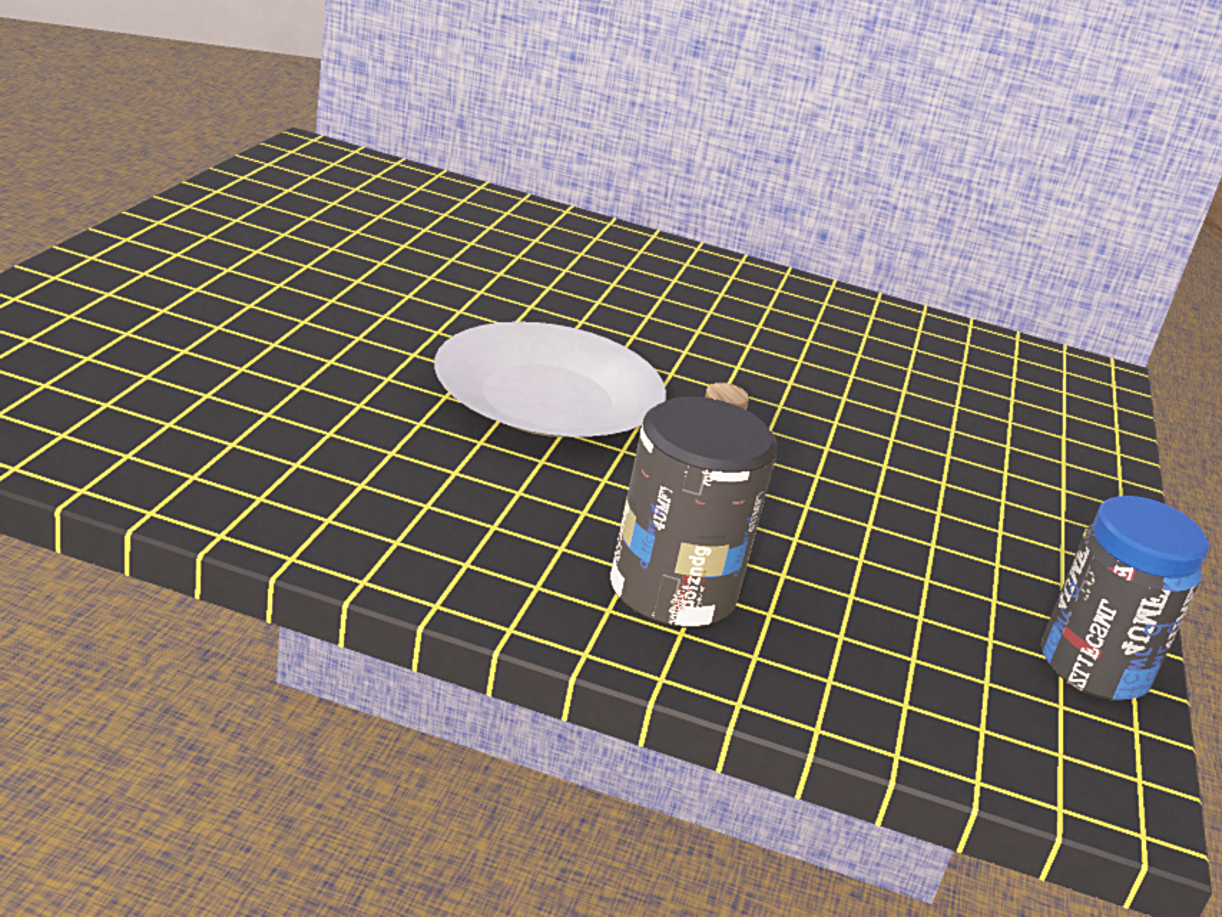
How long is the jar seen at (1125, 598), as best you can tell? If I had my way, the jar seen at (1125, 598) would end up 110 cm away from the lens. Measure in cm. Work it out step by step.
Depth ≈ 77.6 cm
Edge pixels: (1087, 692), (1162, 504)
Span in the image = sqrt((1162 - 1087)^2 + (692 - 504)^2) = 202 px
Focal length ≈ 1390 px
Physical span = depth * span in the image / focal length = 77.6 * 202 / 1390 = 11.3 cm
